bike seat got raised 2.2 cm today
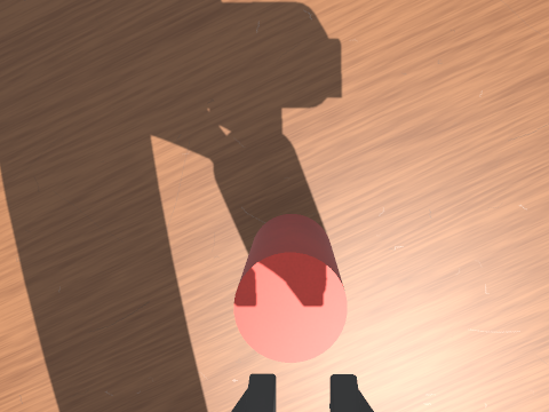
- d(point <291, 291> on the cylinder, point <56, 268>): 12.9 cm
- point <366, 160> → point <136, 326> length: 12.1 cm
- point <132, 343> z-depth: 28 cm
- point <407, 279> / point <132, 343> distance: 12.2 cm
